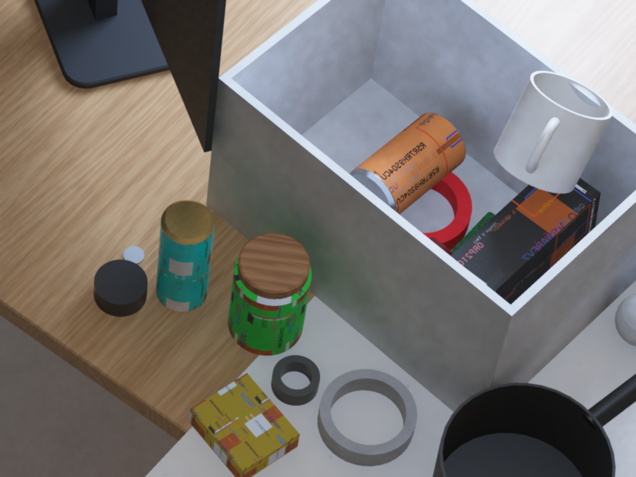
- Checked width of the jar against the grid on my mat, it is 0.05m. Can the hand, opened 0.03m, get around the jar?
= Nope
